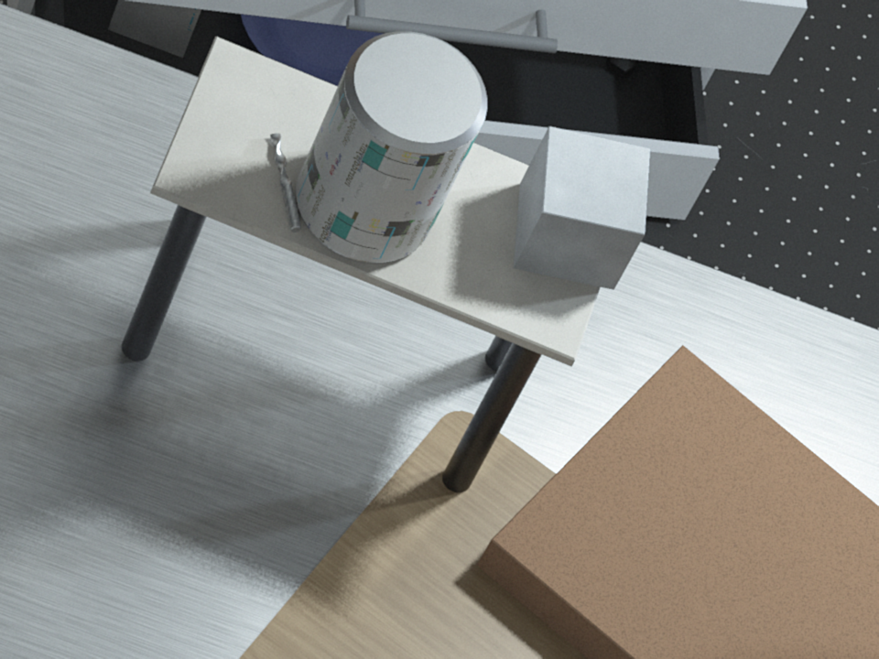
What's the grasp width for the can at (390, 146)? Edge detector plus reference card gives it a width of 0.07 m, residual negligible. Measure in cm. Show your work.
Real size ≈ 7.0 cm (given)
Answer: 7.0 cm
